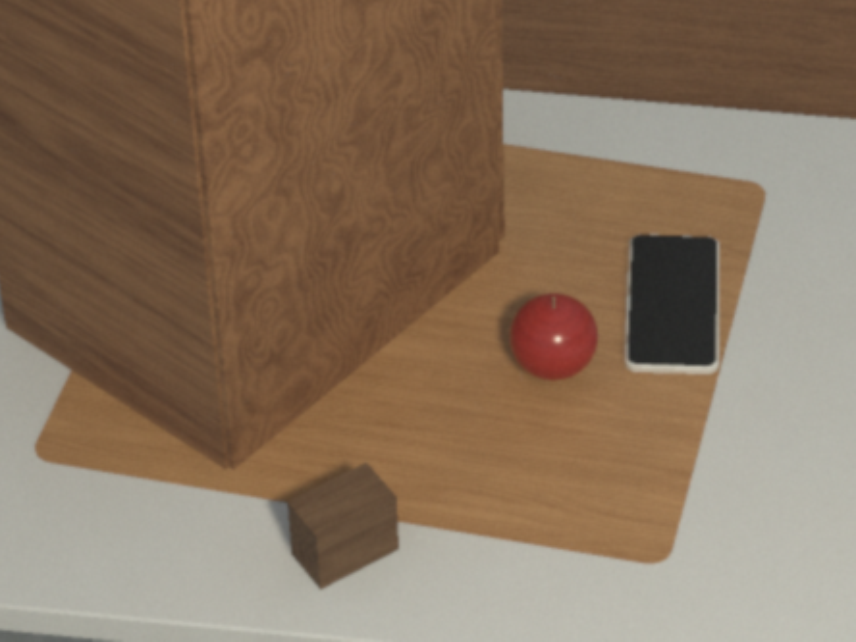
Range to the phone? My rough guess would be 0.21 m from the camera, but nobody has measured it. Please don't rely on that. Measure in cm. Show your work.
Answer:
Real size ≈ 7.3 cm
Edge pixels: (627, 304), (718, 304)
Size in the image = 718 − 627 = 91 px
Focal length ≈ 3060 px
Distance from the camera = focal length × real size ÷ size in the image = 3060 × 7.3 ÷ 91 = 245.5 cm
